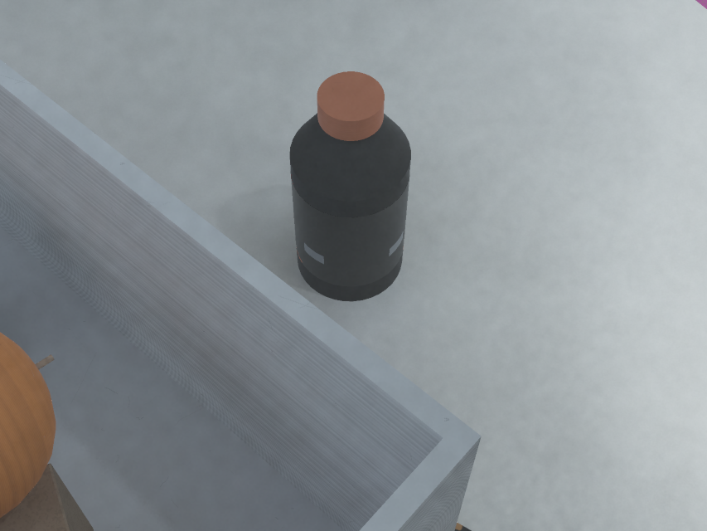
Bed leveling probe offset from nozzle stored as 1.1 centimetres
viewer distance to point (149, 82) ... 61 centimetres.
